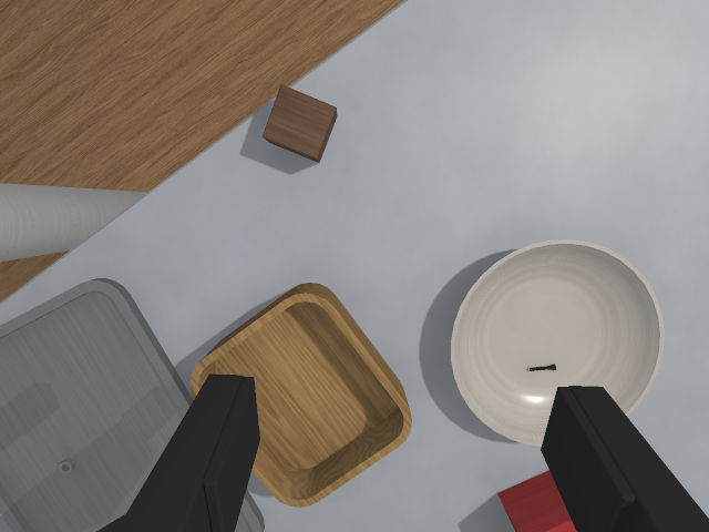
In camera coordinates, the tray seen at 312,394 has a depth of 35.1 cm.
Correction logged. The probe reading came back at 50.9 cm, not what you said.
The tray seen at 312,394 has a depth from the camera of 50.9 cm.
